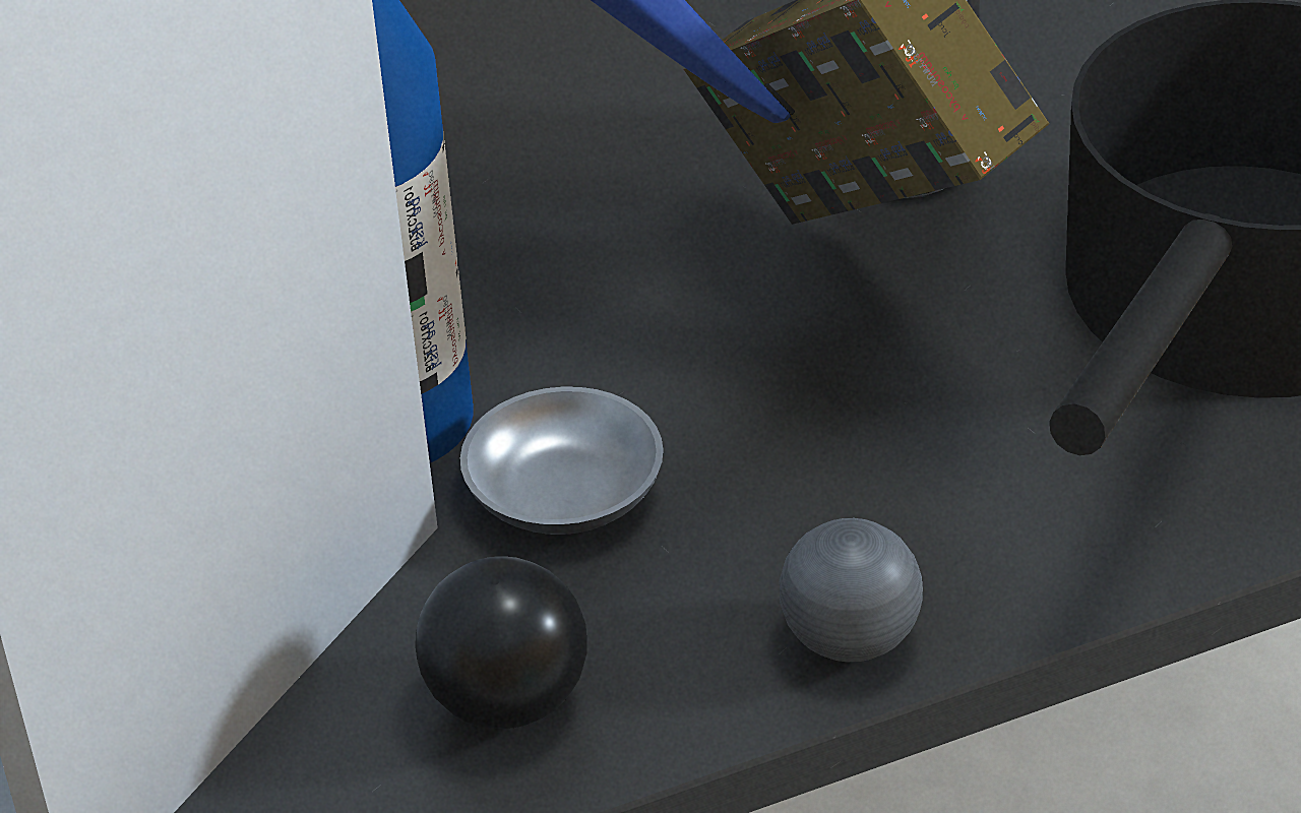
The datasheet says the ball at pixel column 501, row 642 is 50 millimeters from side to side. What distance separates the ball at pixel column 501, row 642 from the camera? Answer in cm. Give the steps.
True size = 5.0 cm (from the question)
Endpoints: (416, 642), (586, 642)
Apparent size = 586 - 416 = 170 px
Focal length ~ 2920 px
Distance from the camera = focal length * true size / apparent size = 2920 * 5.0 / 170 = 85.9 cm
